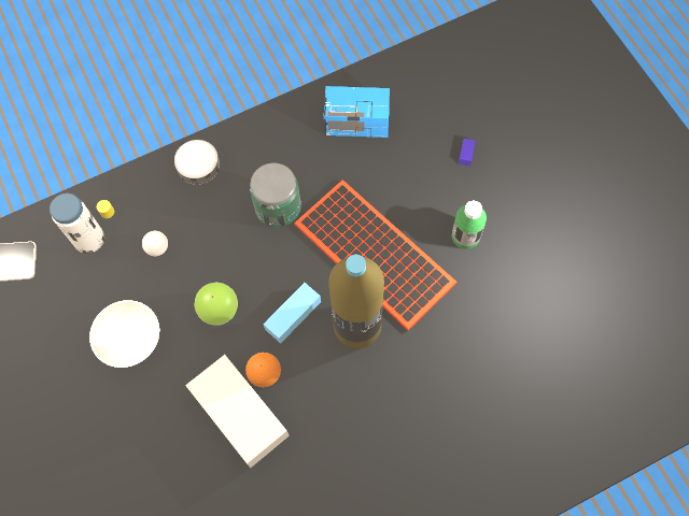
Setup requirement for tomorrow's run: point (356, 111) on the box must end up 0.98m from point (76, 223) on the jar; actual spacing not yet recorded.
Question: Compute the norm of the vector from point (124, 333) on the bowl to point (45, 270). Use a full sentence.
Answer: The 3D distance between point (124, 333) on the bowl and point (45, 270) comes to 0.21m.

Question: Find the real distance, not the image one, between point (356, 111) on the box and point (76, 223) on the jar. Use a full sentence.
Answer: Measured point to point, point (356, 111) on the box and point (76, 223) on the jar are 0.56m apart.

